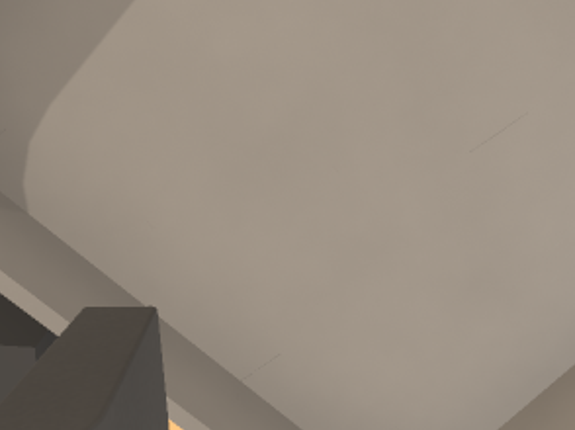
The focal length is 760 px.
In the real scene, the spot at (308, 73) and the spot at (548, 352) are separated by 163 mm, point to point.
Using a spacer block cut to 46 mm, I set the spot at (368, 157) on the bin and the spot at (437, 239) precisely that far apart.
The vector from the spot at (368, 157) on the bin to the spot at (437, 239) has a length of 46 mm.
